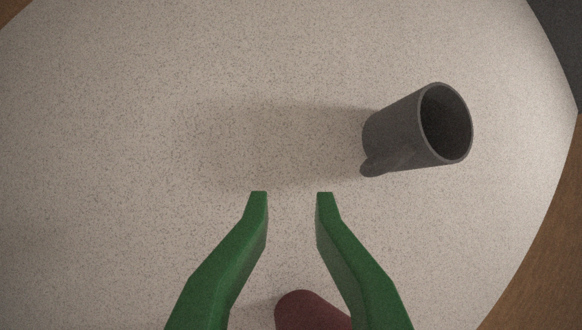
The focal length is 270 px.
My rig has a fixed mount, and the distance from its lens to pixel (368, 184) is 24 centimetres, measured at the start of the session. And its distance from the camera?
24 centimetres
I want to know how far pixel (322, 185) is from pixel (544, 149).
45.6 centimetres
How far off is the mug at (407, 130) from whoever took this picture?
17.6 centimetres
